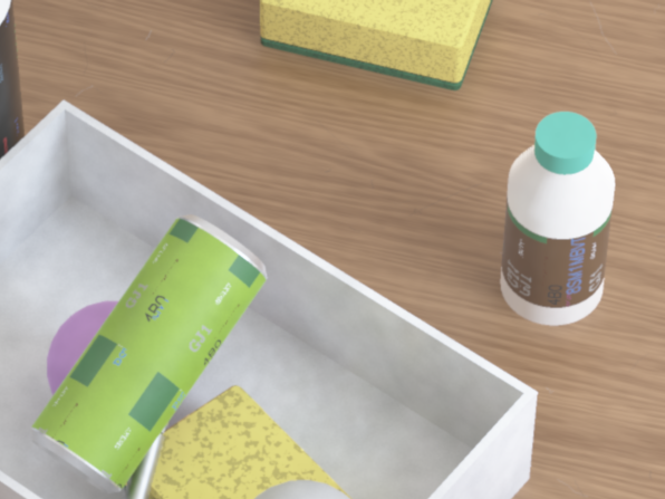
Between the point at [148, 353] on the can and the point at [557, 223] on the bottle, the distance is 22 centimeters.
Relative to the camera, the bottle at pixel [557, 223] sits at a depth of 183 centimeters.
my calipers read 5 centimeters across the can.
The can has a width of 5 centimeters.
